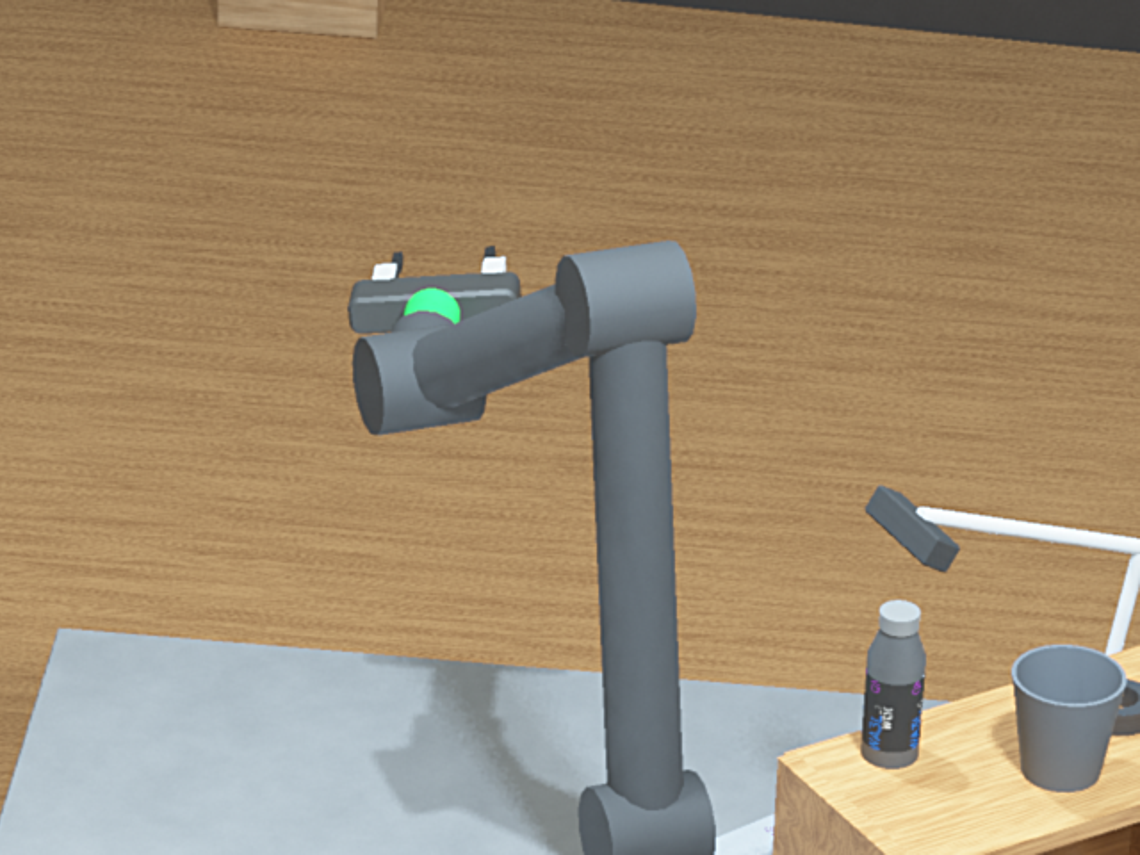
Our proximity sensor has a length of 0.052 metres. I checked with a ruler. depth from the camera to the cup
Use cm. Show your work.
Real size ≈ 11.1 cm
Edges: (1068, 645), (1068, 791)
Size in the image = 791 − 645 = 146 px
Focal length ≈ 6400 px
Depth = focal length × real size ÷ size in the image = 6400 × 11.1 ÷ 146 = 486.6 cm
